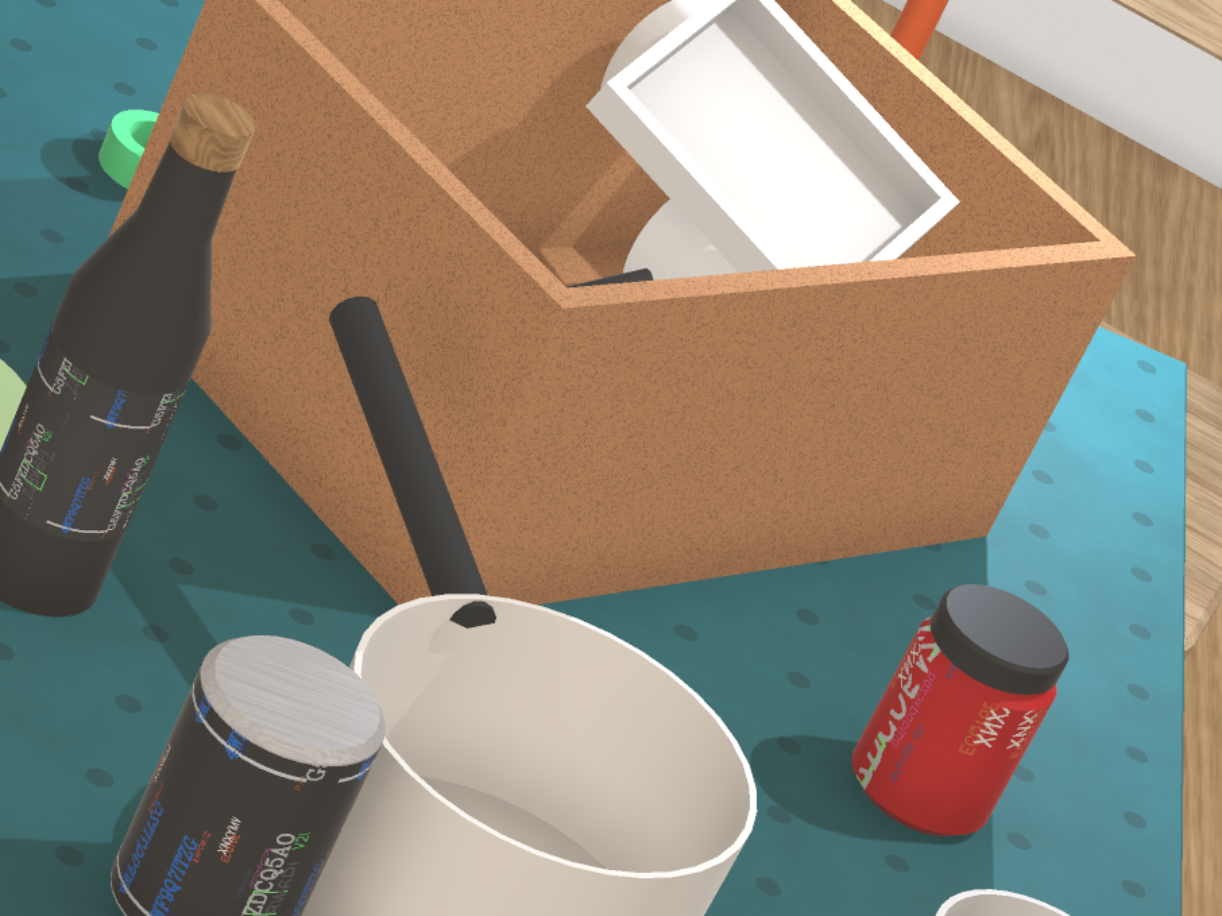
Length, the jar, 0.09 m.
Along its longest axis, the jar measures 0.09 m.
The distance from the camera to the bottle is 1.54 m.
